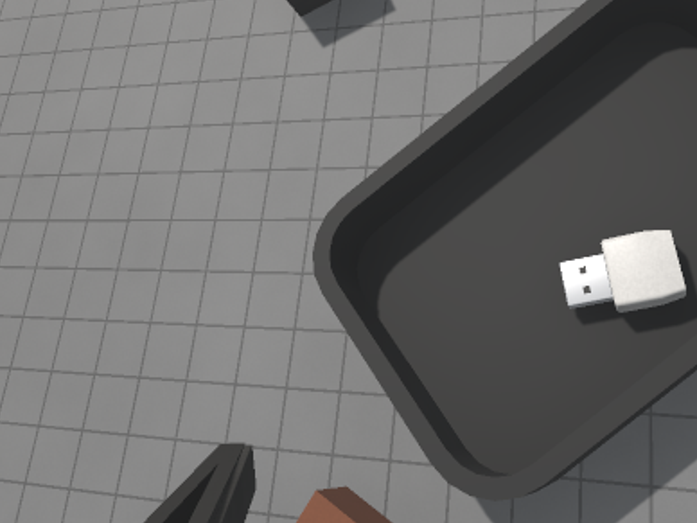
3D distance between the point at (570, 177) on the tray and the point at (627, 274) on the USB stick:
4 cm
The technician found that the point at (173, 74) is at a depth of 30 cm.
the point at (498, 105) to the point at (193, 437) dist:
15 cm
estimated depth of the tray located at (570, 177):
22 cm
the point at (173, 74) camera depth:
30 cm
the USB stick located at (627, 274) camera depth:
20 cm
